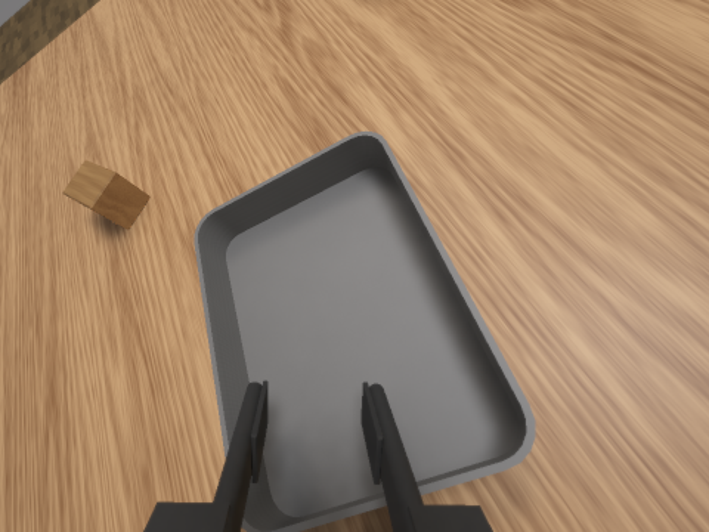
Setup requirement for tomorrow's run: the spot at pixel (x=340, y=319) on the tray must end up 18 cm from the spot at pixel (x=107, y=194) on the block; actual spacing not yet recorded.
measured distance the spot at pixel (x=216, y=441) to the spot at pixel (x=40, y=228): 22.6 cm.
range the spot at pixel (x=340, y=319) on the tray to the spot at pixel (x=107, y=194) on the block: 16 cm.
